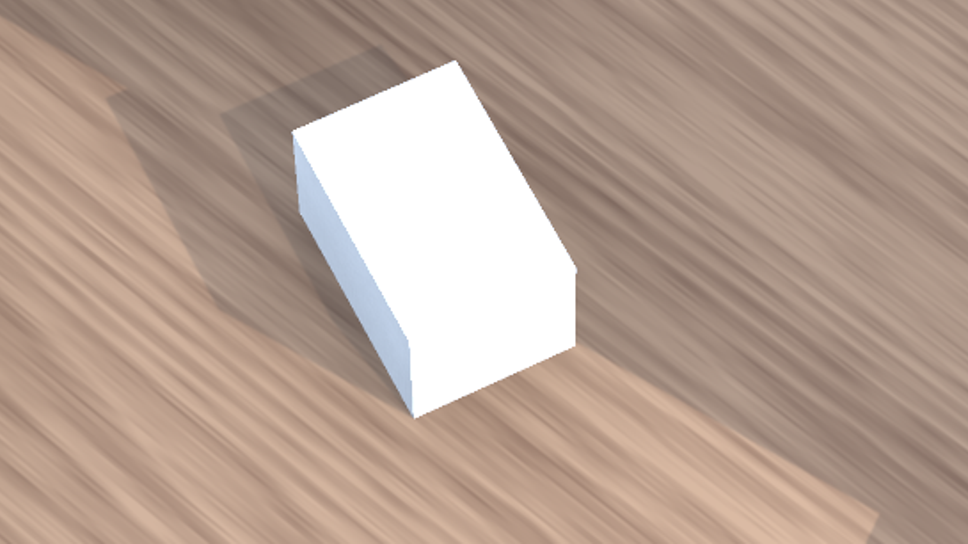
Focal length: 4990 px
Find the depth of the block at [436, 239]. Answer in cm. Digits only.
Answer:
70.6
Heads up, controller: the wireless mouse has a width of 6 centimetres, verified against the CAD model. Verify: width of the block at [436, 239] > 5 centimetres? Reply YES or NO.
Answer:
NO.
